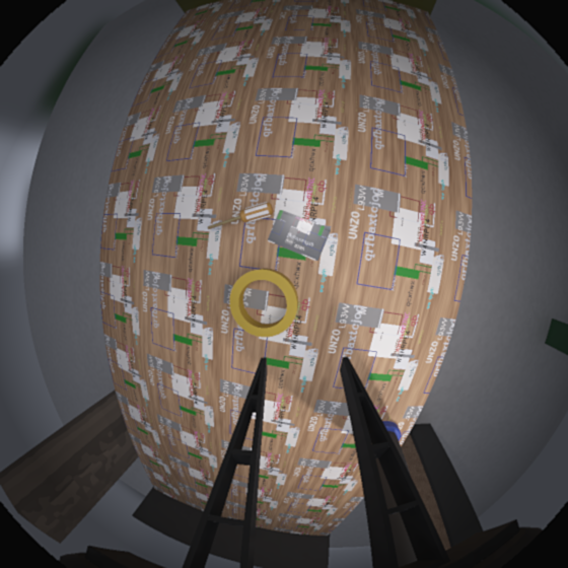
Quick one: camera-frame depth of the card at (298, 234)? 0.336 metres
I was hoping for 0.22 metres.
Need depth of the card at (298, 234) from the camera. 0.336 metres
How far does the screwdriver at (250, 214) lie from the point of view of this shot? 0.322 metres
